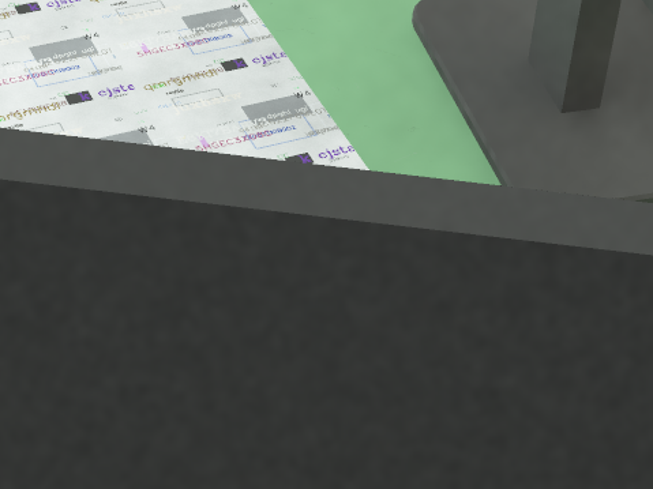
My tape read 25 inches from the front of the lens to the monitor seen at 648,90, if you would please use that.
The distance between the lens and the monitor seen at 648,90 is 25 inches.
